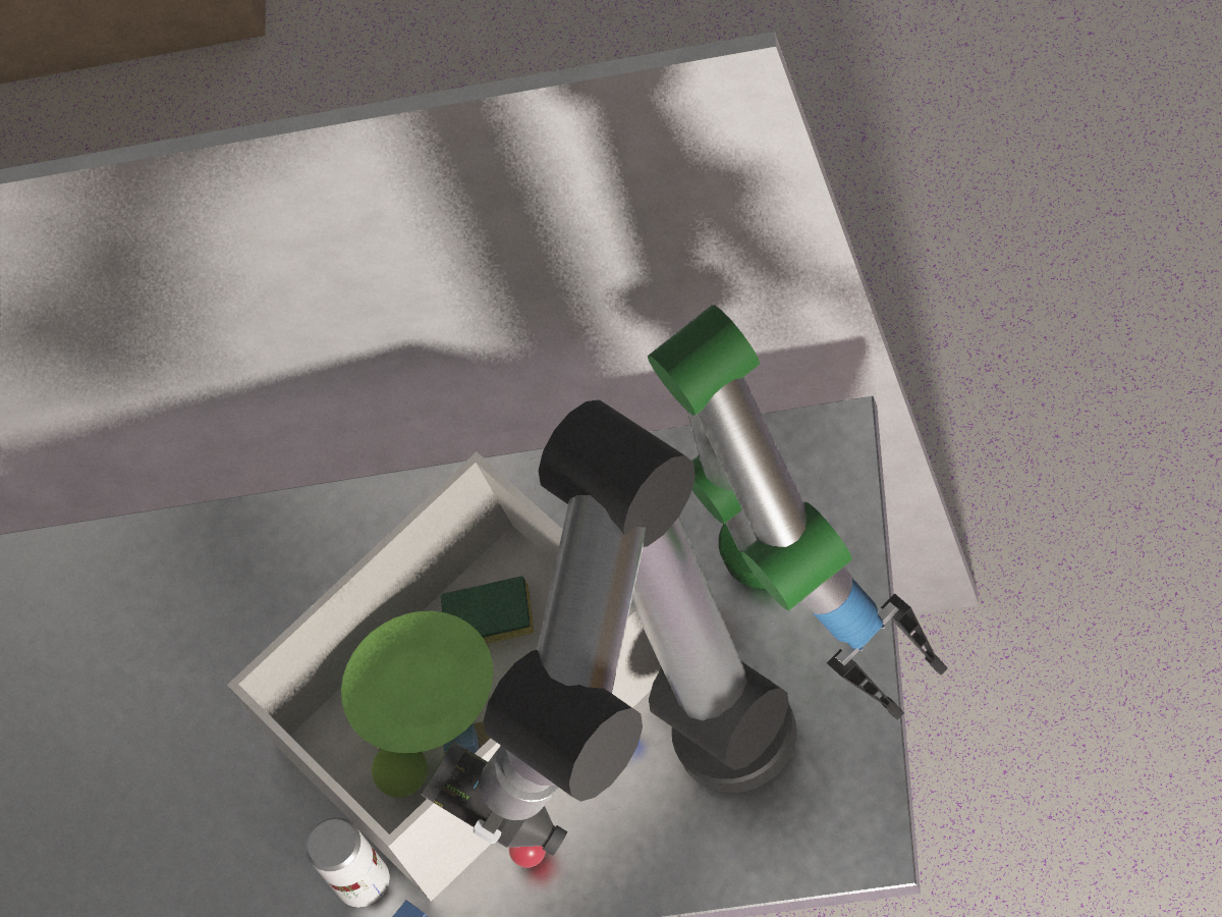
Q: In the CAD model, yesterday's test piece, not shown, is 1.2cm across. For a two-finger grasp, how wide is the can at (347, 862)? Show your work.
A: Depth ≈ 428.2 cm
Endpoints: (326, 880), (369, 844)
Apparent span = sqrt((369 - 326)^2 + (880 - 844)^2) = 56 px
Focal length ≈ 3750 px
True span = depth * apparent span / focal length = 428.2 * 56 / 3750 = 6.4 cm
